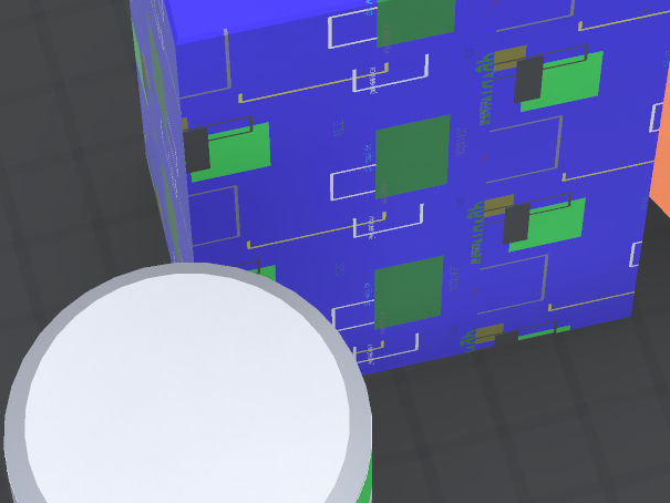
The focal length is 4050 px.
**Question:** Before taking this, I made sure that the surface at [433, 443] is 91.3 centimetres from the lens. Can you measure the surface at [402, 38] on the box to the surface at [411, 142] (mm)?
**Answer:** approx. 46 mm

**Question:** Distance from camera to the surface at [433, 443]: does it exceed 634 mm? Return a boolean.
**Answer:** true

